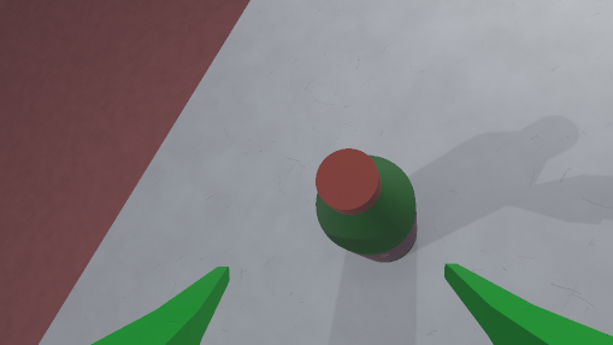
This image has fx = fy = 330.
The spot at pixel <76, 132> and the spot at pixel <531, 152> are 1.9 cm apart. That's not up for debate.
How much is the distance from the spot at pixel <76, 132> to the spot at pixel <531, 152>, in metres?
About 1.94 metres, going by the photo. Is 1.9 cm a typo?

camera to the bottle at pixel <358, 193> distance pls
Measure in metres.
0.149 metres

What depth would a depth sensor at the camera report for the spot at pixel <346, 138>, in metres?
0.346 metres

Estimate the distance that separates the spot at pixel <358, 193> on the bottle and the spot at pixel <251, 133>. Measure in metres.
0.26 metres

